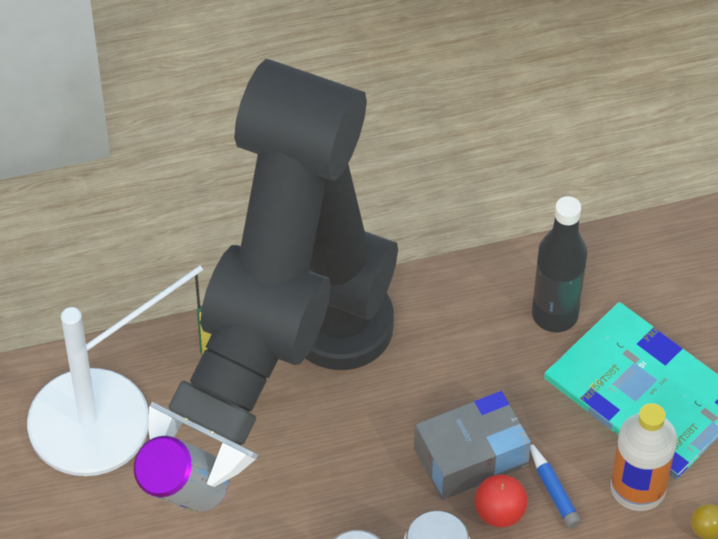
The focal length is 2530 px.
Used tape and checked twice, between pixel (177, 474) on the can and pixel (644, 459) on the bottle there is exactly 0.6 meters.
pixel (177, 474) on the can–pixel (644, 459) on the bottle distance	0.6 meters
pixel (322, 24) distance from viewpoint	4.43 meters
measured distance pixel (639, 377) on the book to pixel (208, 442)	0.54 meters
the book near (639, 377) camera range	3.13 meters
